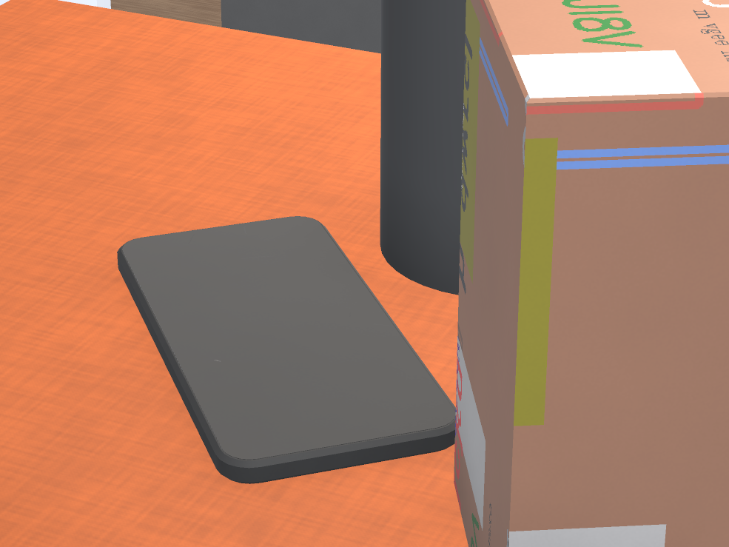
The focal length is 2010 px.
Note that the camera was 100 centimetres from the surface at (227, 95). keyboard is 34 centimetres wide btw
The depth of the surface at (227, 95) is 100 centimetres.
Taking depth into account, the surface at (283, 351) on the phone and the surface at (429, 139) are 10.6 centimetres apart.
